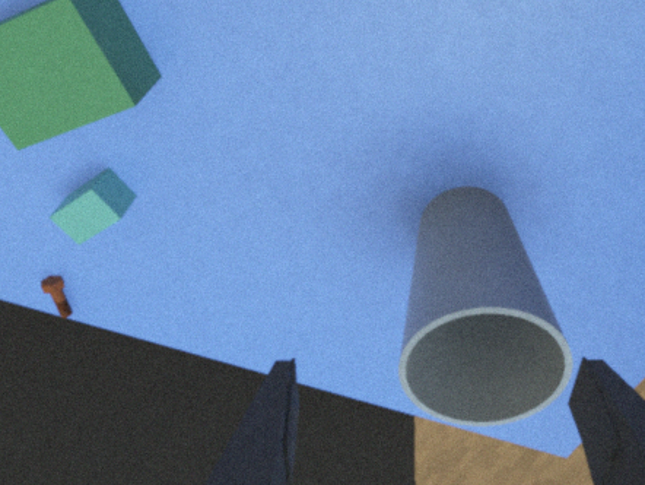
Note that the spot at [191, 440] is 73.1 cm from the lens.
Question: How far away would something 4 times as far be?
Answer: 292.4 cm.

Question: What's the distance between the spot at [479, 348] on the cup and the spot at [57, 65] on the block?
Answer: 23.2 cm.

